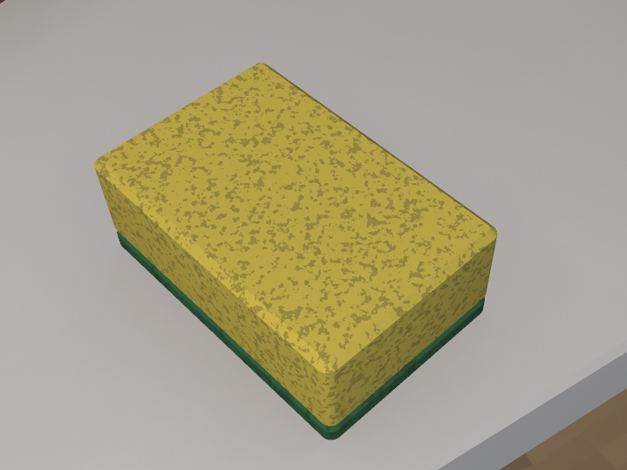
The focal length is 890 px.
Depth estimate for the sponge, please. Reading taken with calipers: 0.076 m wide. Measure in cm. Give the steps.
True span = 7.6 cm (as stated)
Opposite edges: (205, 324), (376, 143)
Span in the image = sqrt((376 - 205)**2 + (324 - 143)**2) = 249 px
Distance = focal length * true span / span in the image = 890 * 7.6 / 249 = 27.2 cm
